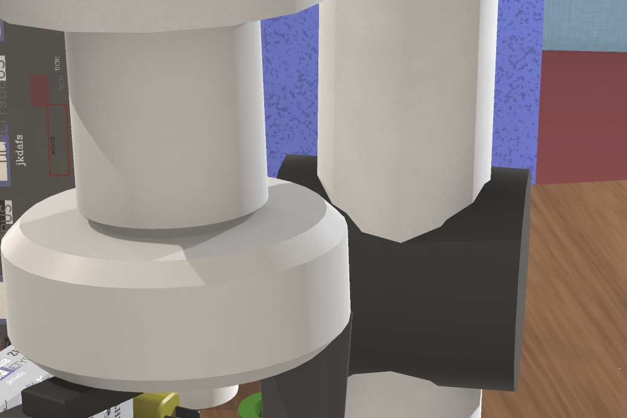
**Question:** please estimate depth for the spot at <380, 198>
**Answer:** 89.1 cm

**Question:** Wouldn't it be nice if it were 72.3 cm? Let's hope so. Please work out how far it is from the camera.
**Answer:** 89.1 cm

